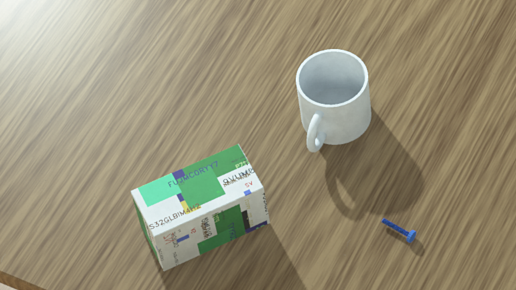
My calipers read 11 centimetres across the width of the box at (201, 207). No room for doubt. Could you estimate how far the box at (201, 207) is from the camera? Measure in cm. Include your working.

True size: about 11.0 cm (as stated)
Endpoints: (144, 232), (259, 180)
Apparent size = sqrt((259 - 144)^2 + (232 - 180)^2) = 126 px
Focal length: about 1800 px
Distance = focal length * true size / apparent size = 1800 * 11.0 / 126 = 157.1 cm
